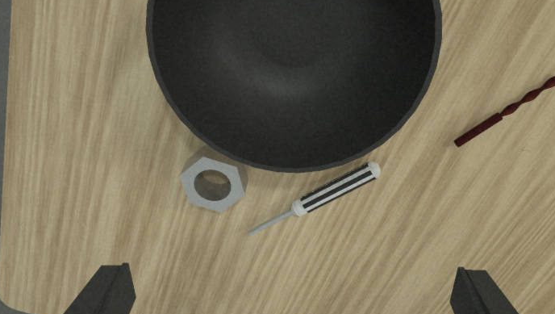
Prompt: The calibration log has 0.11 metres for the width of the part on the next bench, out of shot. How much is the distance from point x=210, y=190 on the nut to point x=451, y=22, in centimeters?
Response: Around 18.6 centimetres

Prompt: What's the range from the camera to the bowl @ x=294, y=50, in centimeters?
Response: Around 26.2 centimetres

